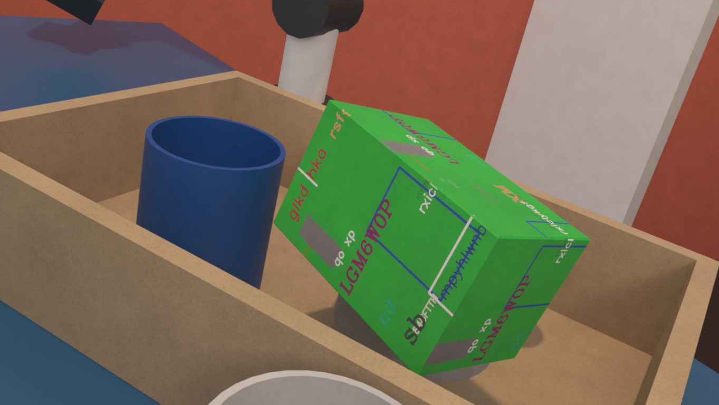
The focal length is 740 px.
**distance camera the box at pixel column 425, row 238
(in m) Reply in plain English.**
That's 0.309 m.

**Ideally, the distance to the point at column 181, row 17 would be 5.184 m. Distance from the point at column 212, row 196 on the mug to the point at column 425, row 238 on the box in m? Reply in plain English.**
That's roughly 0.128 m.

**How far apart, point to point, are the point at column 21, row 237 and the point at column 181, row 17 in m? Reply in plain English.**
2.218 m

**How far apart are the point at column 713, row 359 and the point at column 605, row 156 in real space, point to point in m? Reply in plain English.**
Around 0.783 m.

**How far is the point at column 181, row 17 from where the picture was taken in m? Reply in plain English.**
Roughly 2.452 m.

